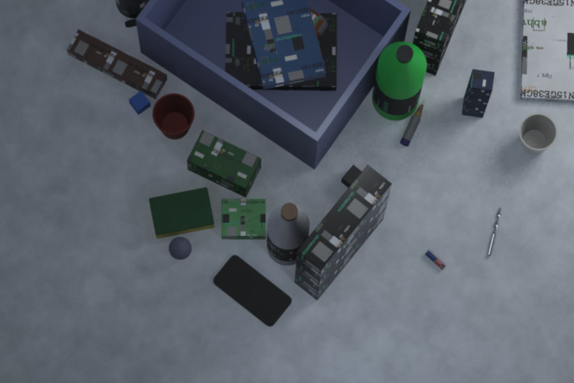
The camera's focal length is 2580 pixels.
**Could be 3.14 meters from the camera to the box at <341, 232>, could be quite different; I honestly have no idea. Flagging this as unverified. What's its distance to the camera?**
~4.51 meters

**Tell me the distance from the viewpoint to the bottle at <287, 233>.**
~4.58 meters

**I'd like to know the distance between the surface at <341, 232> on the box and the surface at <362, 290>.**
~0.31 meters

